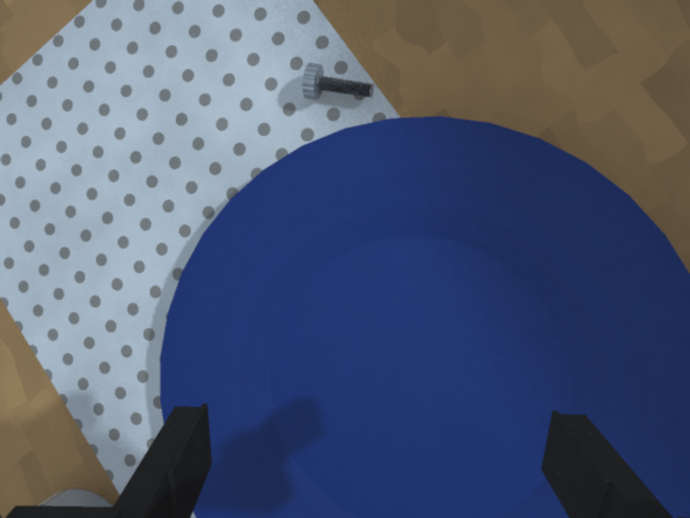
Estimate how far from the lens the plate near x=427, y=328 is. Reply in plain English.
0.177 m or so.

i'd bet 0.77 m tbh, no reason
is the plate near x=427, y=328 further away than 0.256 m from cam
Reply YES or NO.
NO

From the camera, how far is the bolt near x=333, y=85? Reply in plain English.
The bolt near x=333, y=85 sits about 0.178 m away.

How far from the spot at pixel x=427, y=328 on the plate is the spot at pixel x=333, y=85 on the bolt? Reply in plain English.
Around 0.108 m.

